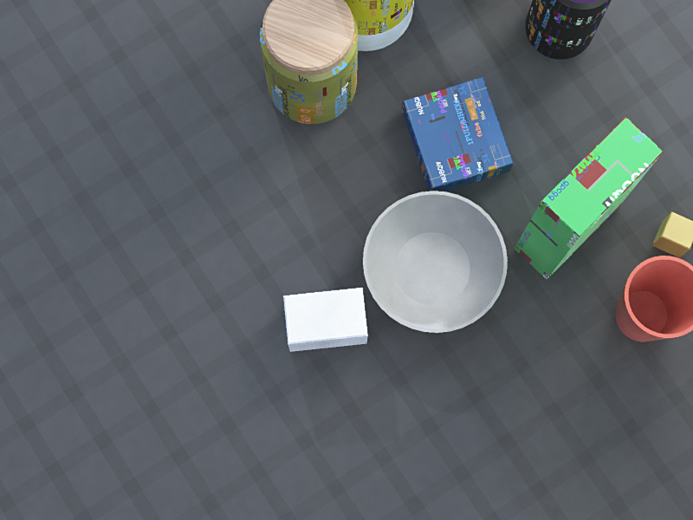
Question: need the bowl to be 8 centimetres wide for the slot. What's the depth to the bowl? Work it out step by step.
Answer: True span: about 12.2 cm
Endpoints: (384, 211), (485, 312)
Span in pixels = sqrt((485 - 384)^2 + (312 - 211)^2) = 143 px
Focal length: about 1390 px
Depth = focal length * true span / span in pixels = 1390 * 12.2 / 143 = 118.6 cm
